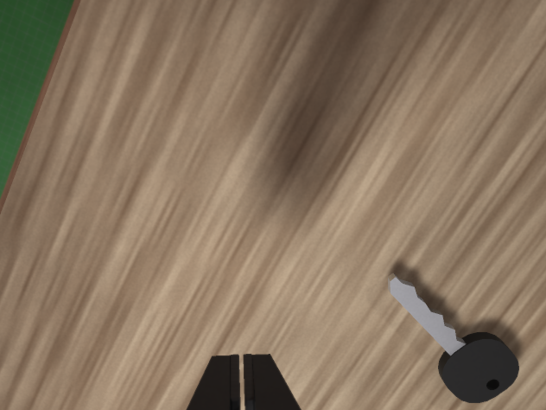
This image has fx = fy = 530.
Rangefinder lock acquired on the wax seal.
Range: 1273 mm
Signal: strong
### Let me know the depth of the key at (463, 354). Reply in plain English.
Maybe 164 mm.

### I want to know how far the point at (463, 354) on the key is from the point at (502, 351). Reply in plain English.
roughly 12 mm

